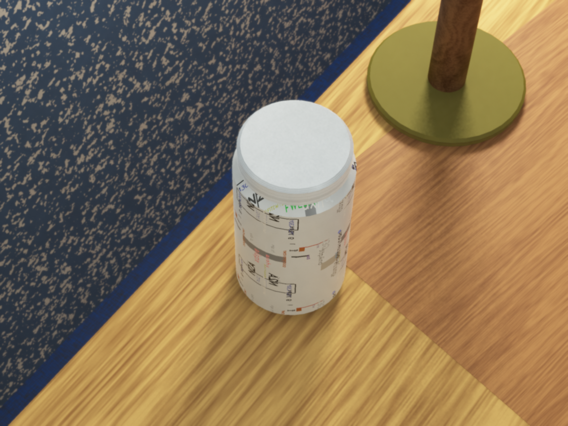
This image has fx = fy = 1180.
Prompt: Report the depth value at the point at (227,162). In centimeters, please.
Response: The camera is 153.2 centimeters from the point at (227,162).

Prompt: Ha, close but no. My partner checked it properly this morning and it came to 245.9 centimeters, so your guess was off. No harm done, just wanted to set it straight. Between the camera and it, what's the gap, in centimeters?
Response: Depth: 245.9 centimeters.

